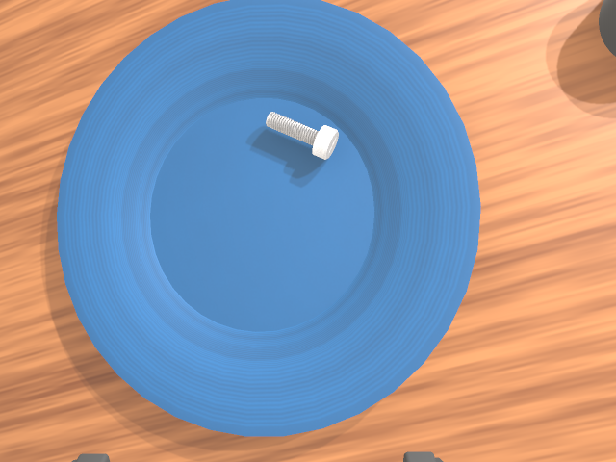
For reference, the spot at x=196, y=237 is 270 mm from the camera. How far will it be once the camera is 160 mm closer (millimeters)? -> 110 mm.
